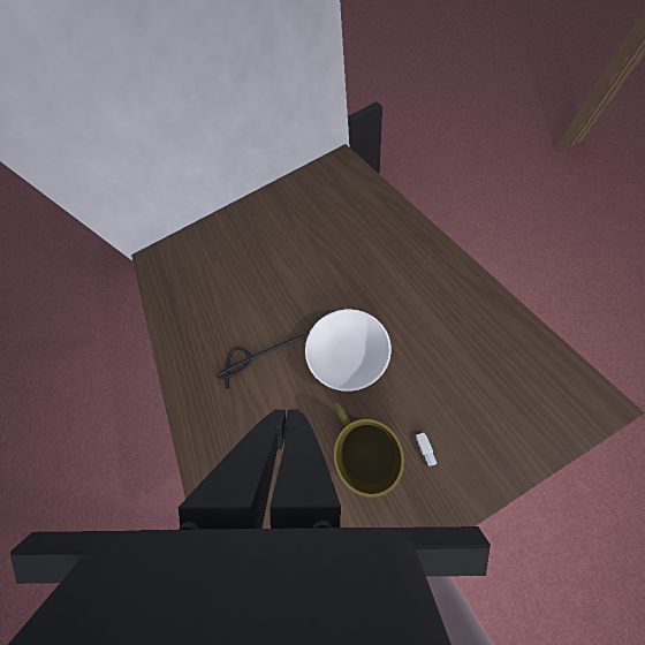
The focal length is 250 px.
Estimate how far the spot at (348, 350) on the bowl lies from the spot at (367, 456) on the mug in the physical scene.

approximately 16.4 centimetres

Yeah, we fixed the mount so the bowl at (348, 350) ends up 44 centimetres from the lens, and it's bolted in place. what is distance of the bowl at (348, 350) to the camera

44 centimetres

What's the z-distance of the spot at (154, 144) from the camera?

approximately 49.6 centimetres

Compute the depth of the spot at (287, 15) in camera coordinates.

approximately 44.6 centimetres

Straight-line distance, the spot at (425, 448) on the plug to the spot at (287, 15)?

approximately 75 centimetres

